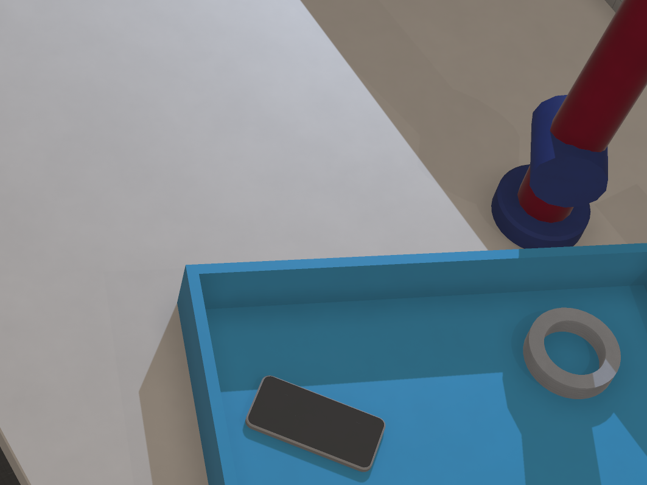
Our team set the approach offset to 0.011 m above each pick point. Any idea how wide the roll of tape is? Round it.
0.1 m.
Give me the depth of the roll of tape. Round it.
1.9 m.
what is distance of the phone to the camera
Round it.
1.8 m.
